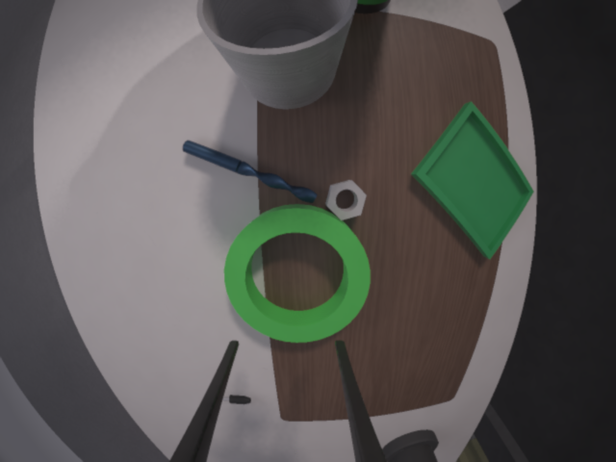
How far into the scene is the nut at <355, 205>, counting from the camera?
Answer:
That's 0.182 m.
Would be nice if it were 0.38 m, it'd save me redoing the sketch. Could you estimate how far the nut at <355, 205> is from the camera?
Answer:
0.182 m or so.
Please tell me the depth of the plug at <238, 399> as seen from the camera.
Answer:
It's about 0.231 m away.
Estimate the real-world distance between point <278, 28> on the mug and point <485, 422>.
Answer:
roughly 2.037 m
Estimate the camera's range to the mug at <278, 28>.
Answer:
Looks like 0.154 m.
